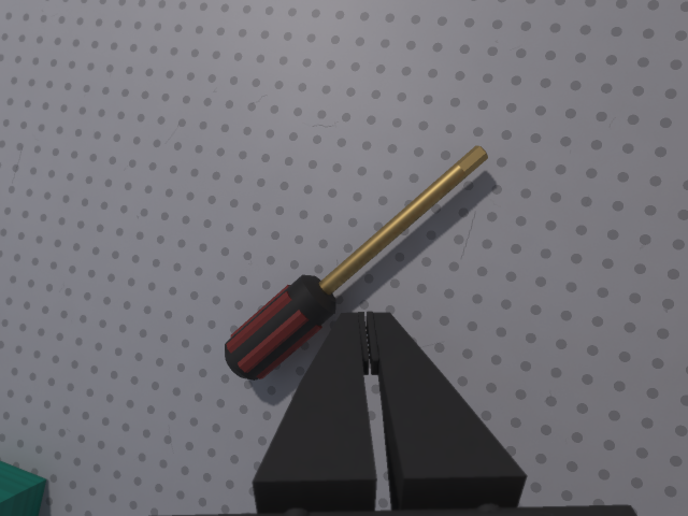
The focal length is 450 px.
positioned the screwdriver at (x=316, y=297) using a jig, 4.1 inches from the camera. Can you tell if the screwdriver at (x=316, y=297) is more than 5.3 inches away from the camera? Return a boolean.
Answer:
false
